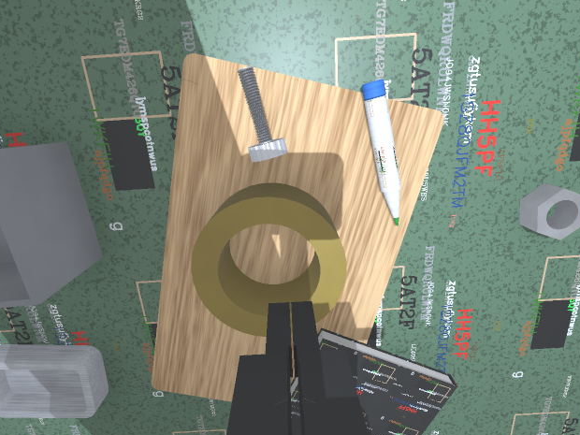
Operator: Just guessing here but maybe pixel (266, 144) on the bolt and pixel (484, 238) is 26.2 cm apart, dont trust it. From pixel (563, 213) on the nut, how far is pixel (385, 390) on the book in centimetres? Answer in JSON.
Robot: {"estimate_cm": 22.5}
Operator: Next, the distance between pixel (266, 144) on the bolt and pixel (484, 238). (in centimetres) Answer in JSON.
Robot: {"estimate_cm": 20.9}
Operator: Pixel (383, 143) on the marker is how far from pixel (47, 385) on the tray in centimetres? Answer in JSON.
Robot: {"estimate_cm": 40.3}
